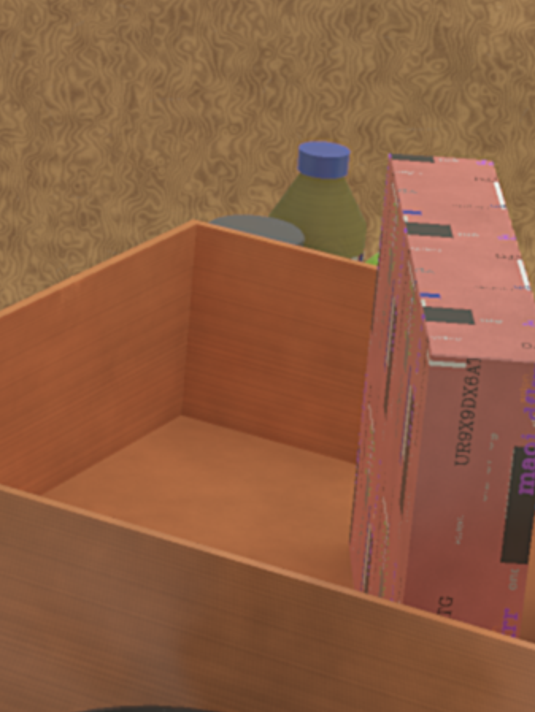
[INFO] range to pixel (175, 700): 4.8 ft
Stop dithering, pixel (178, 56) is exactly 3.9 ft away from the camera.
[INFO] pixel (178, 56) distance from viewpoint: 3.9 ft
